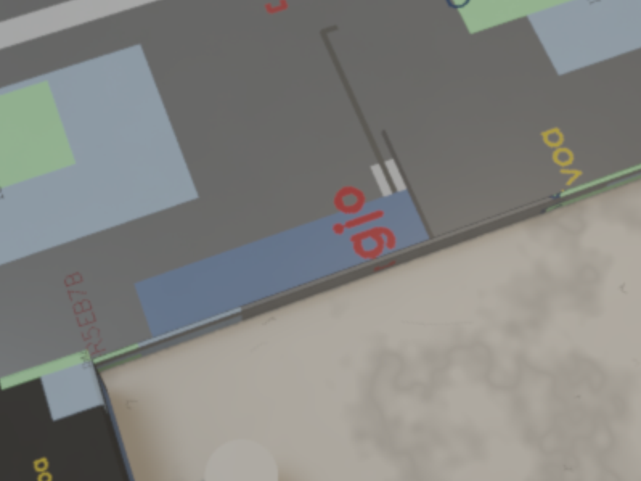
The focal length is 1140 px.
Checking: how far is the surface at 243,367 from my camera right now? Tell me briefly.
Roughly 31.1 centimeters.
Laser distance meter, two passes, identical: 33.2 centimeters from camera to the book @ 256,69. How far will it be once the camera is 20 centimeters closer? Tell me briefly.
Going by the figure you gave, it's 13.2 centimeters.
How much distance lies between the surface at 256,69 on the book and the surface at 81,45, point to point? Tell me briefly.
Straight line: 5.2 centimeters.
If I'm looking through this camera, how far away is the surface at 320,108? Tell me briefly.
The camera is 32.9 centimeters from the surface at 320,108.
